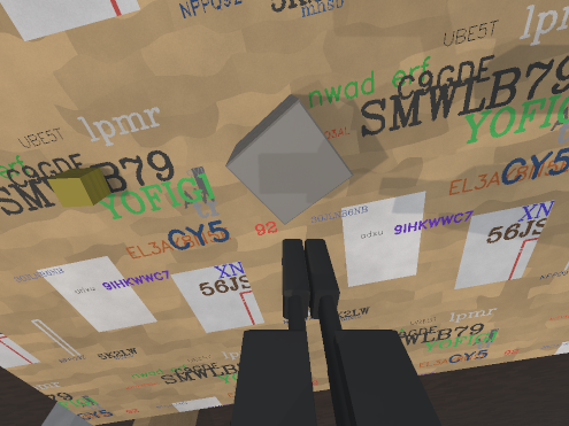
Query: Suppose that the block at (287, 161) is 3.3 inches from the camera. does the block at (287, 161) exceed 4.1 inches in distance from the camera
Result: No.
